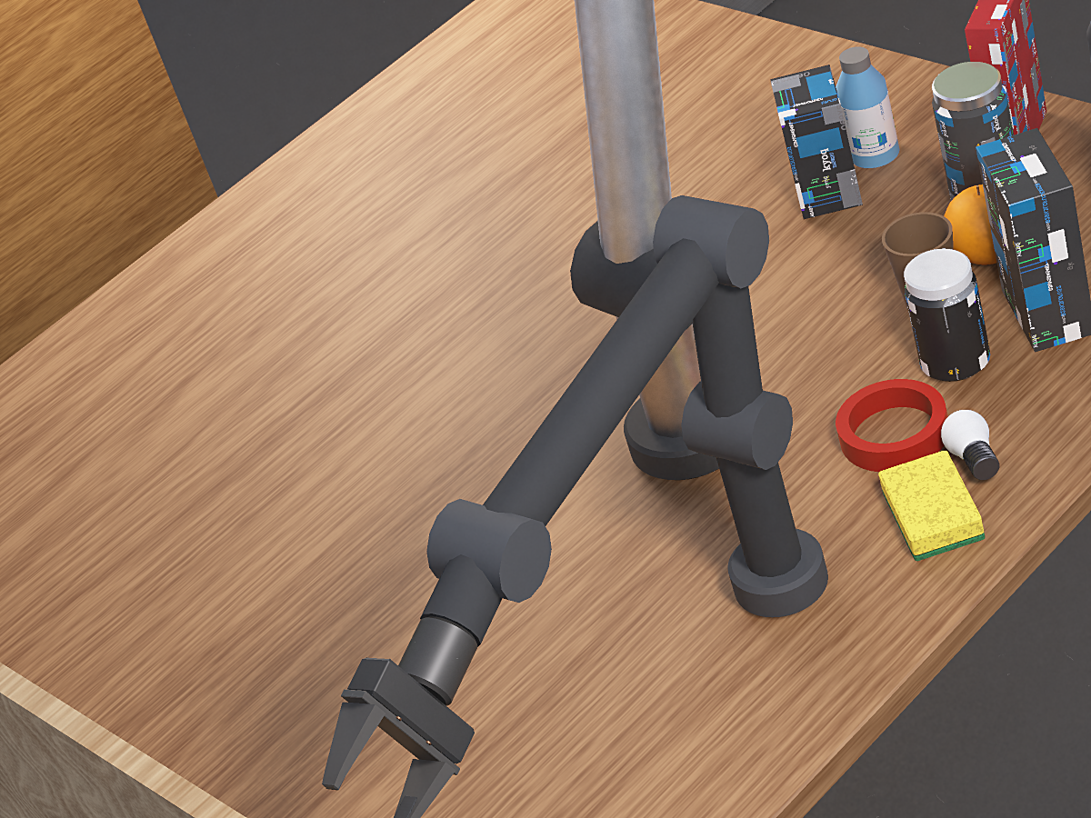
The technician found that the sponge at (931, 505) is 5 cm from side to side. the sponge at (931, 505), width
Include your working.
True size = 5.0 cm, as given
There's nothing to calculate: the width is 5.0 cm.
